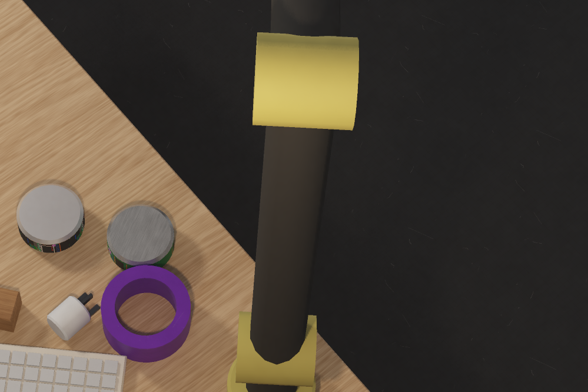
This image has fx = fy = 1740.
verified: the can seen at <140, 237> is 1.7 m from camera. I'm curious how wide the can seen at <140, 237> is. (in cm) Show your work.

Depth = 170.0 cm (given)
Opposite edges: (107, 239), (173, 234)
Size in the image = sqrt((173 - 107)^2 + (239 - 234)^2) = 66 px
Physical size = depth * size in the image / focal length = 170.0 * 66 / 1740 = 6.4 cm
